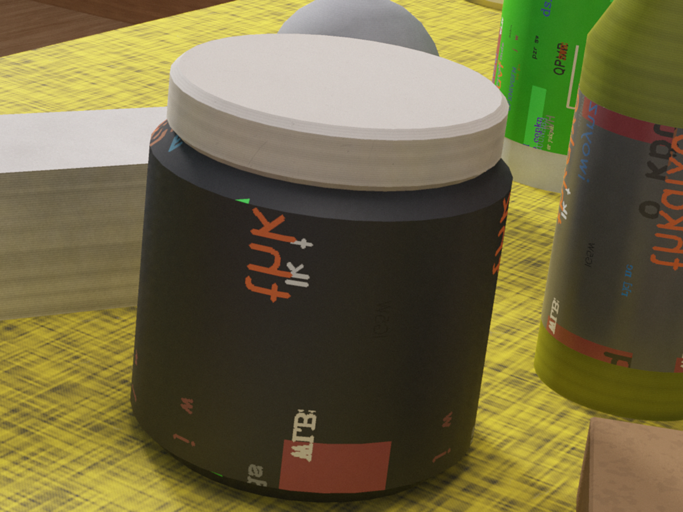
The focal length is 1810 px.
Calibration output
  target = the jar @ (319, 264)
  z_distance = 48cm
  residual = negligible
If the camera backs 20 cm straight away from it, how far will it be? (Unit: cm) 68
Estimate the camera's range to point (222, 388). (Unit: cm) 50
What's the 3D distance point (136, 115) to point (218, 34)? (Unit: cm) 33.3
